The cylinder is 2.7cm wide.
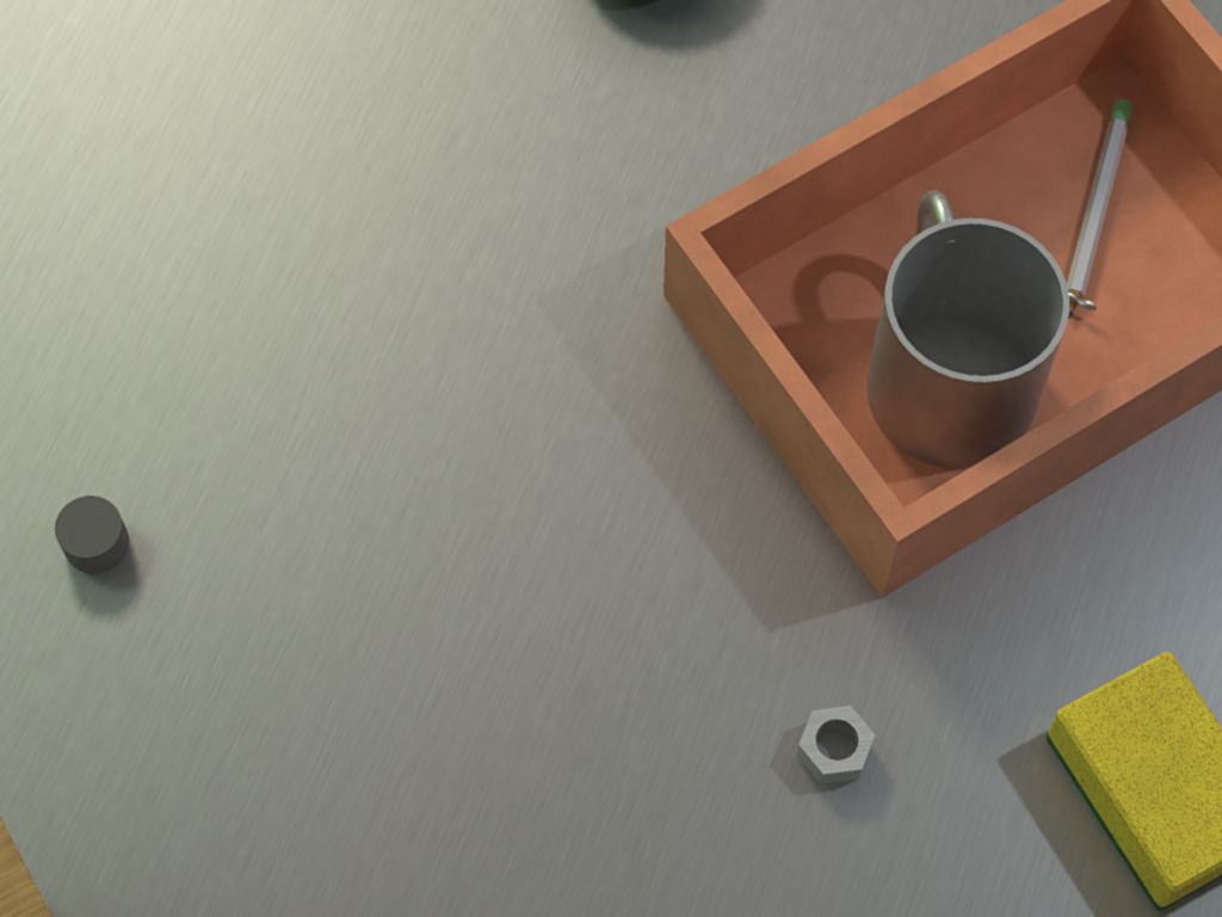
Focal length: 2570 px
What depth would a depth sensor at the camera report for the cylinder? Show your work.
Actual size = 2.7 cm (from the question)
Endpoints: (63, 549), (122, 519)
Size in pixels = √((122 − 63)² + (549 − 519)²) = 66 px
Depth = focal length × actual size / size in pixels = 2570 × 2.7 / 66 = 105.1 cm
